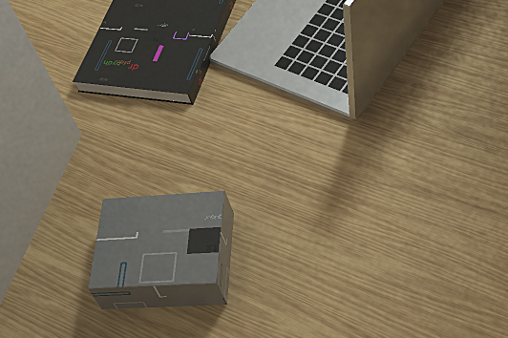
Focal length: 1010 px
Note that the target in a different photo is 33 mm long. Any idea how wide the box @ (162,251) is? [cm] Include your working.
Depth ≈ 106.2 cm
Endpoints: (94, 252), (230, 247)
Size in pixels = sqrt((230 - 94)^2 + (252 - 247)^2) = 136 px
Real size = depth * size in pixels / focal length = 106.2 * 136 / 1010 = 14.3 cm
